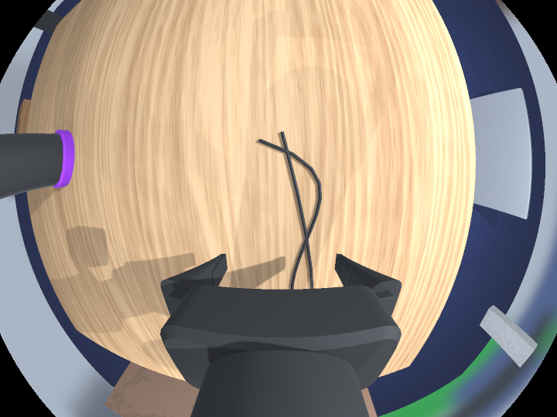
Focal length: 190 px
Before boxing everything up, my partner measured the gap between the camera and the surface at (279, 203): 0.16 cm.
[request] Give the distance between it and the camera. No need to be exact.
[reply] It looks closer to 0.16 m, so I'd double-check that 0.16 cm.
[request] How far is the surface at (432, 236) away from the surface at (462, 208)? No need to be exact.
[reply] 0.06 m.
